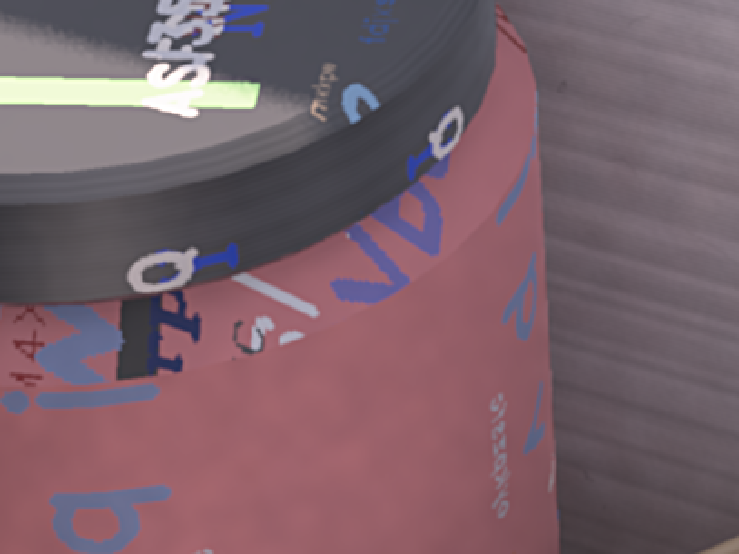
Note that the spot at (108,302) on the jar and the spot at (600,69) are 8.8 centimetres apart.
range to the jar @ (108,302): 45.1 centimetres
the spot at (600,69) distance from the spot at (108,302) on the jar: 8.8 centimetres
